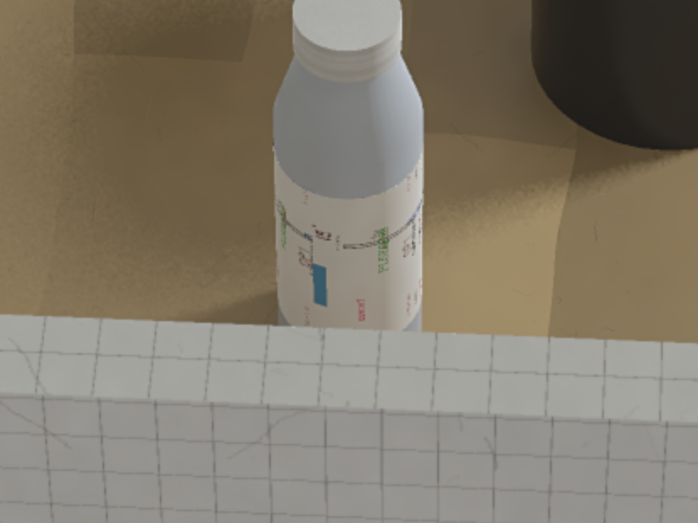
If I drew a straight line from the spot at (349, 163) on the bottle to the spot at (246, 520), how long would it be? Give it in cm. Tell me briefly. ~40.6 centimetres
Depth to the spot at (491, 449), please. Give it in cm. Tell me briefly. Somewhere near 101.5 centimetres.
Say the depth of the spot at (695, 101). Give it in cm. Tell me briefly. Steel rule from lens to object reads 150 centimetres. From what you told me, 150 centimetres.
